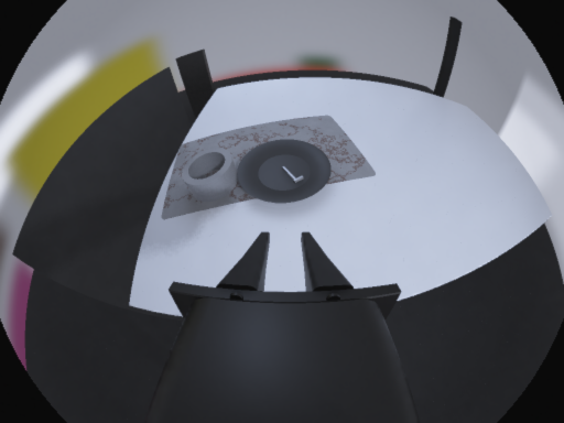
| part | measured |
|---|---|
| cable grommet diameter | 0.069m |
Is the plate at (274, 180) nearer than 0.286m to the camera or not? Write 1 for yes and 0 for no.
0
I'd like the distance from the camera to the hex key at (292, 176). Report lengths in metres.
0.34
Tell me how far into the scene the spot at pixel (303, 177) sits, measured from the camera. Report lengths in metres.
0.339
